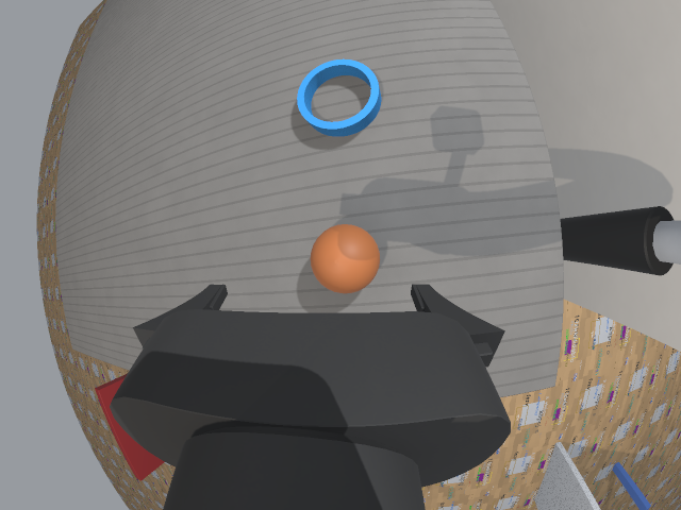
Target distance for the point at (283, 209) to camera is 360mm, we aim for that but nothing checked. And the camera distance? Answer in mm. 317mm
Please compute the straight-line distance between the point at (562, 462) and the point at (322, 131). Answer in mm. 1802mm
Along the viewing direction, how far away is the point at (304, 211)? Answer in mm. 311mm
